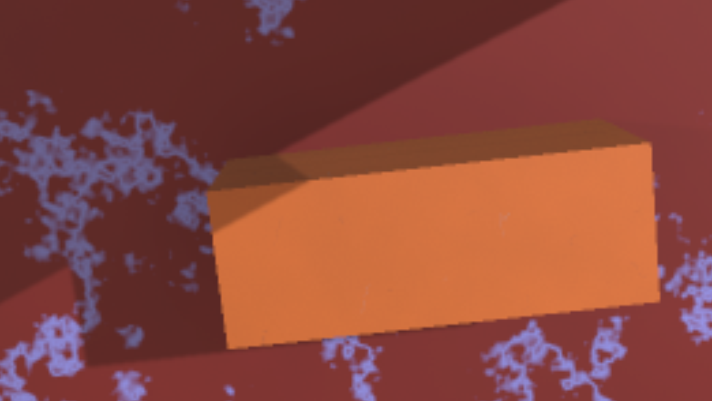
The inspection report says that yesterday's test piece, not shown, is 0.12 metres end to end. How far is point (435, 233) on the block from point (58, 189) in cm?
13.8
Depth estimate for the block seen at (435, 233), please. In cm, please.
34.9
